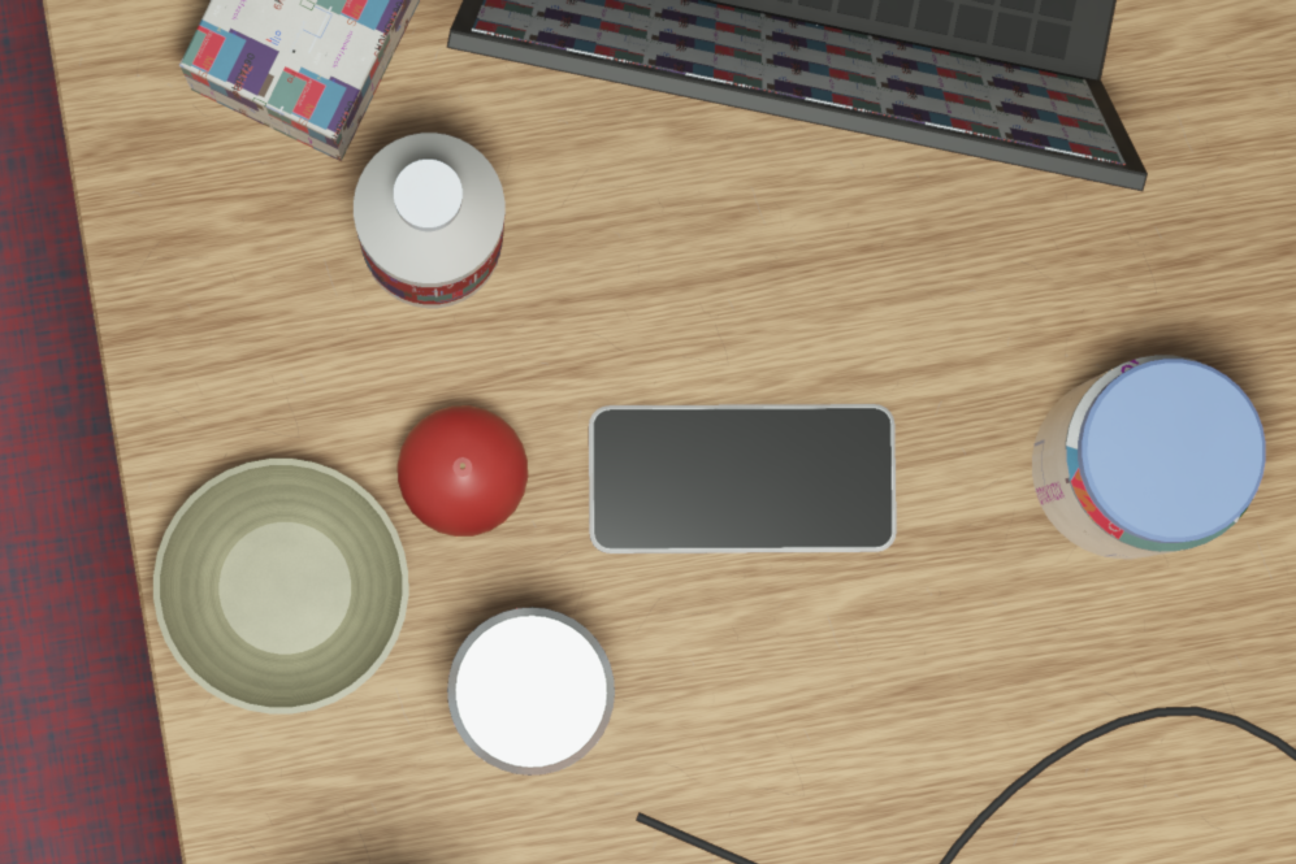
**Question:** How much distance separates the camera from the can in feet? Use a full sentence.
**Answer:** Relative to the camera, the can sits at a depth of 4.5 ft.

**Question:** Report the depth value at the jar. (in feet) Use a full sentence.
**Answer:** The jar sits 4.5 ft from the camera.

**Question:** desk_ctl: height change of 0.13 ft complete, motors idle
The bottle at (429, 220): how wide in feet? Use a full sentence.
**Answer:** The width across the bottle at (429, 220) works out to 0.2 ft.

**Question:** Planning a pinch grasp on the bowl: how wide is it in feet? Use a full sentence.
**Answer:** Width-wise, the bowl comes in at 0.4 ft.

